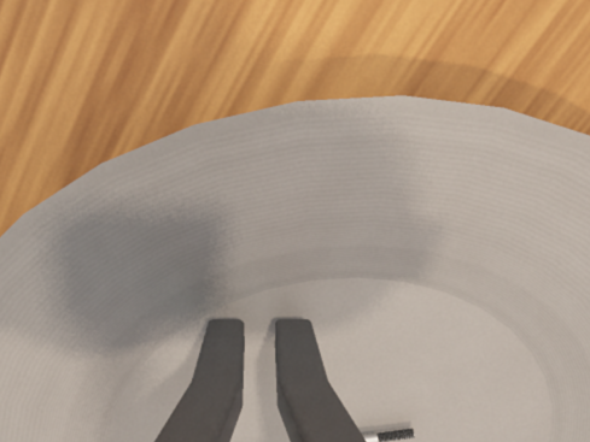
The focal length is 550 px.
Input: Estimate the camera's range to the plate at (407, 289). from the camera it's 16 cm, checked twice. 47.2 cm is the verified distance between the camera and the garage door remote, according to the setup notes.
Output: The plate at (407, 289) sits 16 cm from the camera.
